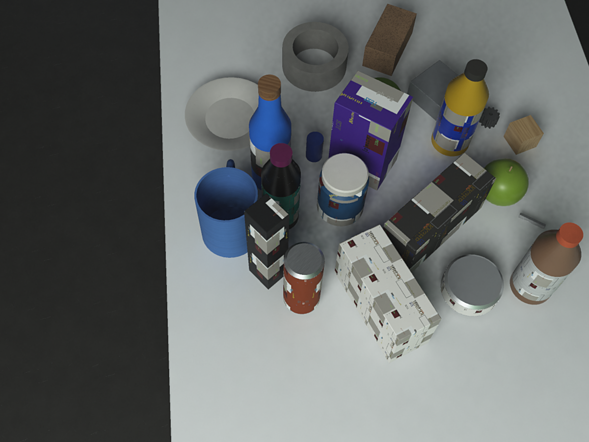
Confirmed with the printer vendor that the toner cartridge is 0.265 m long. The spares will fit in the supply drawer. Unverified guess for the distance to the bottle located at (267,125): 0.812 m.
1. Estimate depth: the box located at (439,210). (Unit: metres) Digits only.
1.036
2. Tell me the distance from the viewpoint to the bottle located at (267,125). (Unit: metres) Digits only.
1.006
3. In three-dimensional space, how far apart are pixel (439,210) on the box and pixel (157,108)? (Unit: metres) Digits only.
1.341
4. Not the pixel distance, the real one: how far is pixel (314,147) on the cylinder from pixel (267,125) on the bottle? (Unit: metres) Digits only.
0.148
